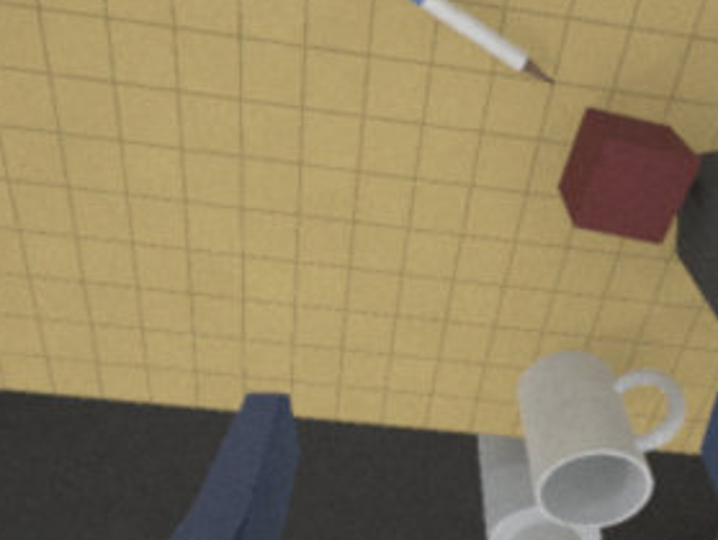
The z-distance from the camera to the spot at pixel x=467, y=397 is 458 millimetres.
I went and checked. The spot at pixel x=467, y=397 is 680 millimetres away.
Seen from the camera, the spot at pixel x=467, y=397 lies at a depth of 680 millimetres.
